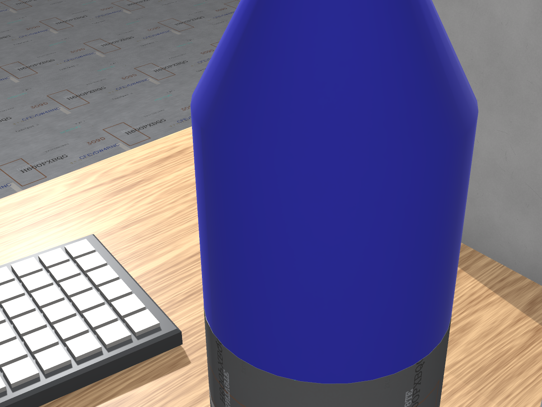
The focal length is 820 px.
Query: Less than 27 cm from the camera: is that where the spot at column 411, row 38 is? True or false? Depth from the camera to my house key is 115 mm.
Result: true
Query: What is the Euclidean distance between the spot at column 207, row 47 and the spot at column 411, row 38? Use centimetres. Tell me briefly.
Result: Somewhere around 319.4 cm.
